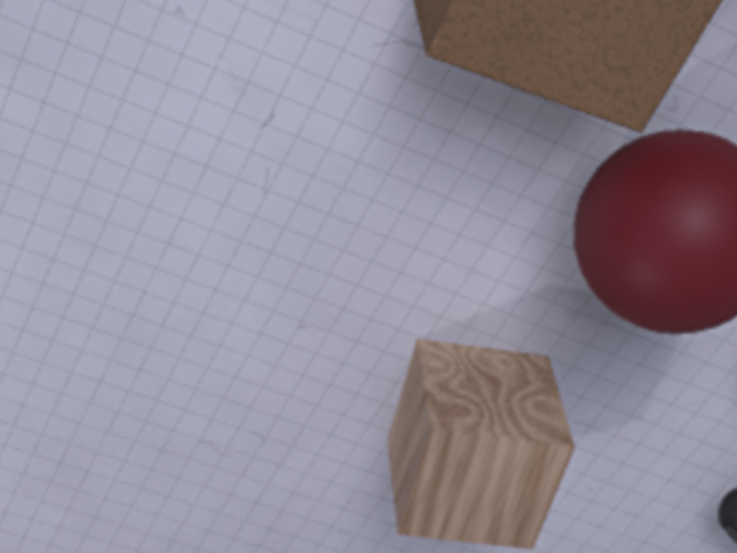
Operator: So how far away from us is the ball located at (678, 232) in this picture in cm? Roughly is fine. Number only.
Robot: 34
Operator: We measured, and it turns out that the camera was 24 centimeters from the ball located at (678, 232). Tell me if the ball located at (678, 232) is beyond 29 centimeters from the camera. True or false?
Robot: False
